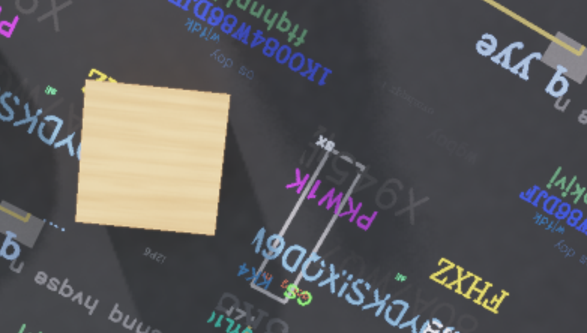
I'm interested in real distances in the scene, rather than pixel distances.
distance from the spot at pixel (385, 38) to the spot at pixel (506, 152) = 6 centimeters
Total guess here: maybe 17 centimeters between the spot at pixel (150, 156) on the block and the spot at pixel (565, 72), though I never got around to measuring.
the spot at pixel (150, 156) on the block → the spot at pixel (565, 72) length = 16 centimeters
